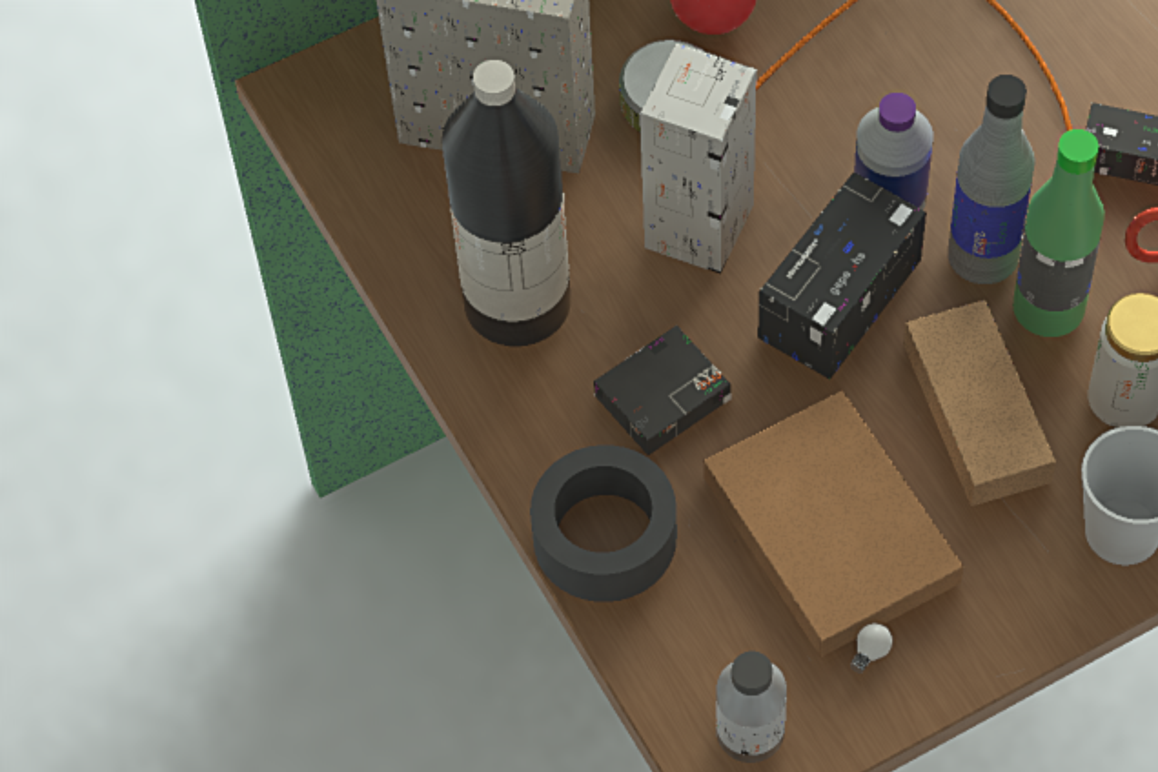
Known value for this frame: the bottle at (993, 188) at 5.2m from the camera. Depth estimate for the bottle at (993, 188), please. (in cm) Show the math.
Depth: about 520.0 cm (from the question)
No estimate is needed, so the answer is 520.0 cm.
